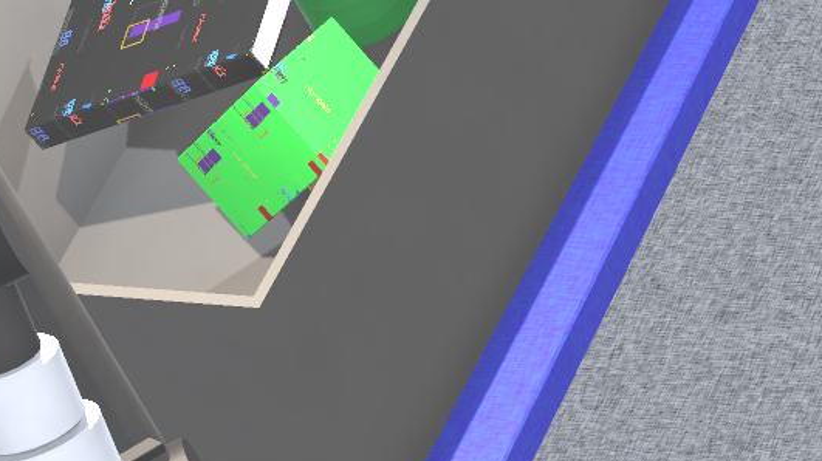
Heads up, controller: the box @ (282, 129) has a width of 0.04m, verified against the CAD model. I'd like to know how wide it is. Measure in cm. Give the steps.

Physical span = 4.0 cm, as given
So the width is 4.0 cm.
